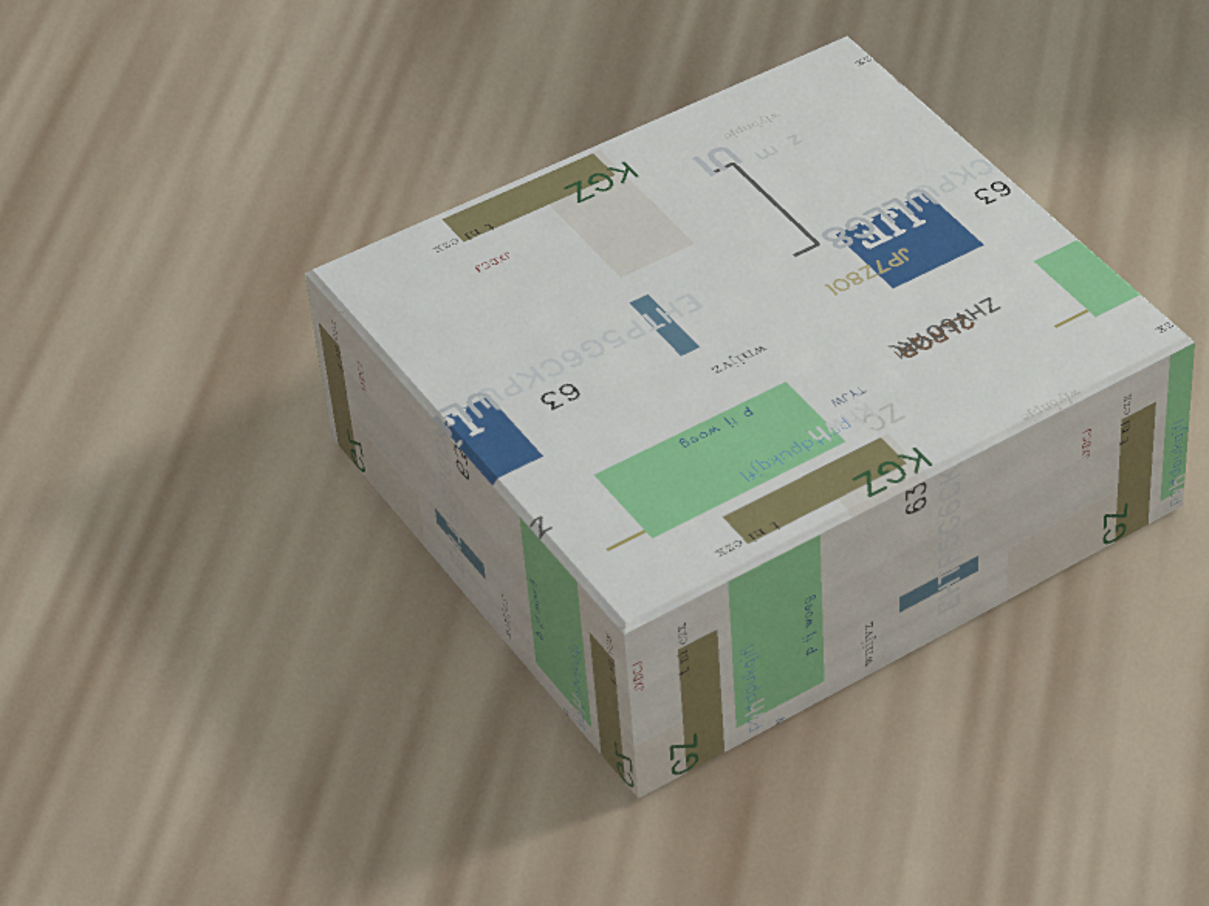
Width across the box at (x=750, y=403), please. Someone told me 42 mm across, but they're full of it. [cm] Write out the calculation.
Depth ≈ 43.5 cm
Opposite edges: (434, 556), (1056, 221)
Size in the image = √((1056 - 434)² + (556 - 221)²) = 706 px
Focal length ≈ 3450 px
Actual size = depth · size in the image / focal length = 43.5 · 706 / 3450 = 8.9 cm
